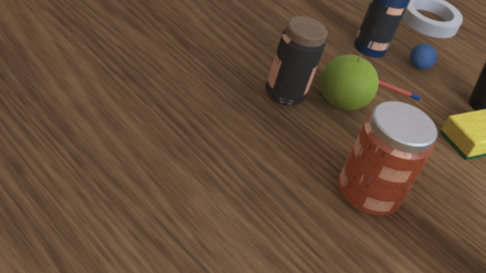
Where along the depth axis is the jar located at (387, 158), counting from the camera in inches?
approximately 29 inches

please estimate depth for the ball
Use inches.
approximately 41 inches

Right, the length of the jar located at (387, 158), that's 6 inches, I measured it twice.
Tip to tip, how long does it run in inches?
6 inches

